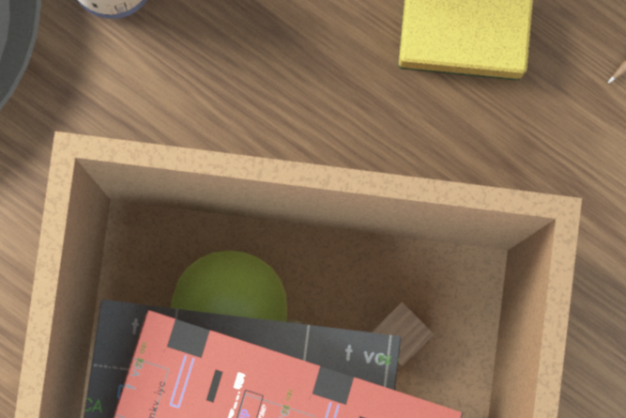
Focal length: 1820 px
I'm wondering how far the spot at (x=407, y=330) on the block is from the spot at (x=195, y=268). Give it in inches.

5.8

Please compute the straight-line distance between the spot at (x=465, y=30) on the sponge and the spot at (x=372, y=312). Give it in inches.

7.9

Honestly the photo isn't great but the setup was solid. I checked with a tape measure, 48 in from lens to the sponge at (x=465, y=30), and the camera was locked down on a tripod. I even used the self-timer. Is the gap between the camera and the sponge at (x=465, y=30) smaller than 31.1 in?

no

